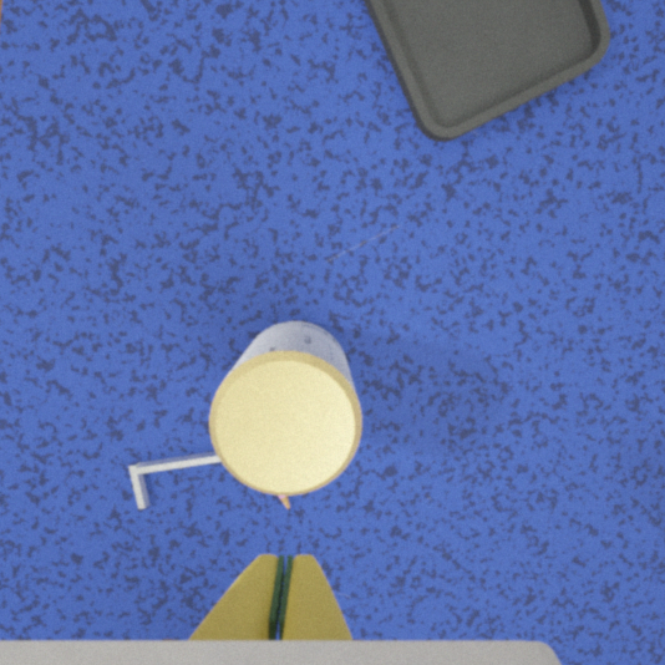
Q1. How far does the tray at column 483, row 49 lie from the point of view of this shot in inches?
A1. 11.6 inches.

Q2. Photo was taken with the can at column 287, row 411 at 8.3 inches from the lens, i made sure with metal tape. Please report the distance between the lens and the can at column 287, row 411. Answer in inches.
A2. 8.3 inches.

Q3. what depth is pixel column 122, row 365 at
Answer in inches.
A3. 12.3 inches.

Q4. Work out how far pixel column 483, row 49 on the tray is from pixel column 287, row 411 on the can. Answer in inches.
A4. 10 inches.

